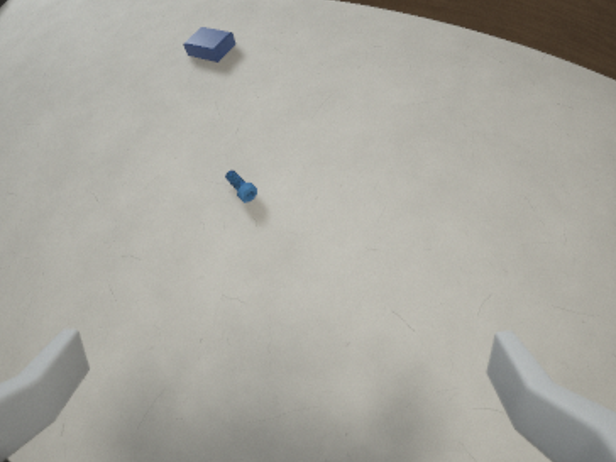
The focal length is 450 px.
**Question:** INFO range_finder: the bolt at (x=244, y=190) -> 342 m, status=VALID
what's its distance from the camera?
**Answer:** It looks closer to 342 mm, so I'd double-check that 342 m.

